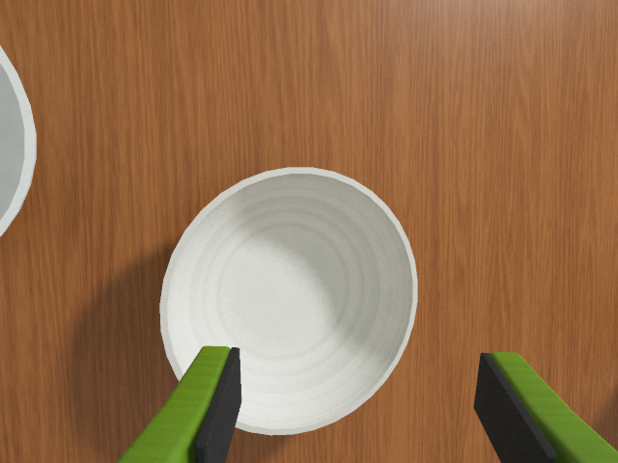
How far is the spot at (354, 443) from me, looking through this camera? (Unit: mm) 264 millimeters
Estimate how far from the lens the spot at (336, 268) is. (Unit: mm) 246 millimeters
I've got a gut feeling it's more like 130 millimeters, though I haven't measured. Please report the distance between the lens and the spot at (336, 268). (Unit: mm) 246 millimeters
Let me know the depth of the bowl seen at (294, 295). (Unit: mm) 238 millimeters
